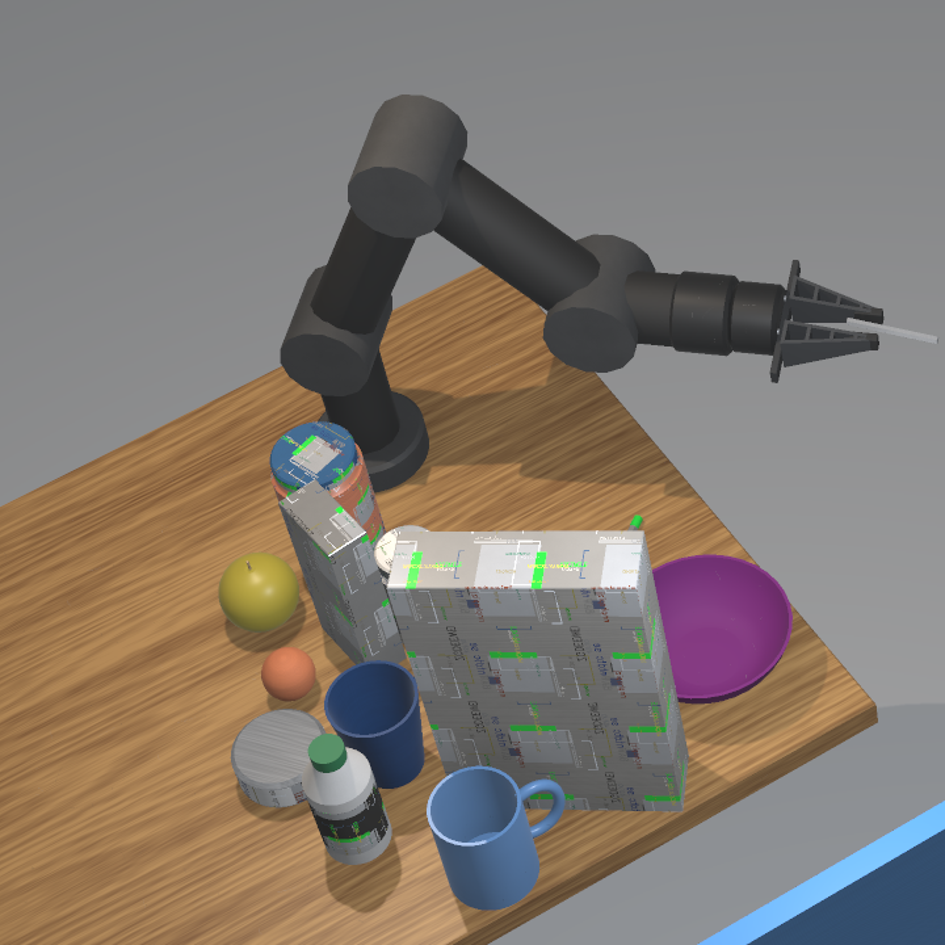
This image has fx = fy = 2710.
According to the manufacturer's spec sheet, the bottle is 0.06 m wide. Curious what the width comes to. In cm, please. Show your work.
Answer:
Actual size = 6.0 cm (given)
There's nothing to calculate: the width is 6.0 cm.
